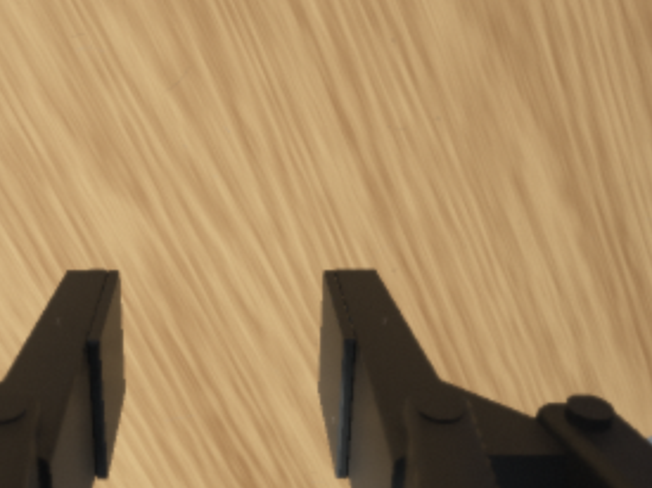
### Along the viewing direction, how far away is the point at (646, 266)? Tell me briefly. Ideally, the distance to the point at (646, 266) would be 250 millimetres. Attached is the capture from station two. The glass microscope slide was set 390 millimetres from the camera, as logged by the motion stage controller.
The depth of the point at (646, 266) is 298 millimetres.

